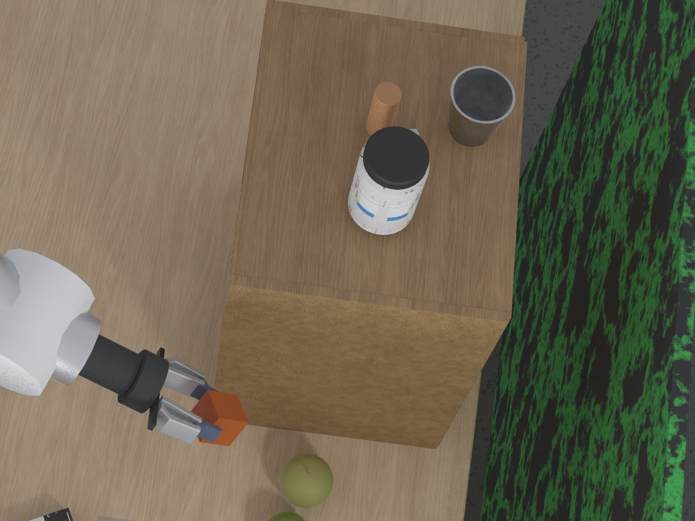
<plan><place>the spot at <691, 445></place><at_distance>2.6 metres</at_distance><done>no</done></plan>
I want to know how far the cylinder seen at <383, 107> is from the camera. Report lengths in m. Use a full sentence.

Along the camera's viewing axis, the cylinder seen at <383, 107> is 1.81 metres out.

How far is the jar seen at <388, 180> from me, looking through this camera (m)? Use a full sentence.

The jar seen at <388, 180> is at a depth of 1.71 metres.

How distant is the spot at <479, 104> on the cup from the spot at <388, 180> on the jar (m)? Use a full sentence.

The spot at <388, 180> on the jar and the spot at <479, 104> on the cup are 0.23 metres apart.

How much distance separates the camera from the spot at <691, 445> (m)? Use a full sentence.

The range from the camera to the spot at <691, 445> is 3.07 metres.

